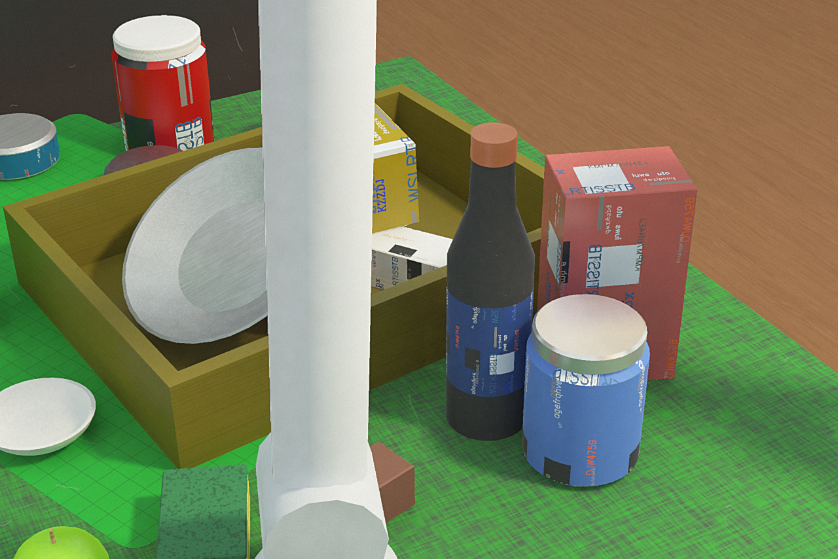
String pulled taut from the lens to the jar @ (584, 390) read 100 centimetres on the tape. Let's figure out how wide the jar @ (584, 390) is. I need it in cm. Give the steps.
Distance from the camera = 100.0 cm (from the question)
Endpoints: (524, 387), (644, 393)
Apparent size = sqrt((644 - 524)**2 + (393 - 387)**2) = 120 px
Focal length ~ 1340 px
Actual size = distance from the camera * apparent size / focal length = 100.0 * 120 / 1340 = 9.0 cm
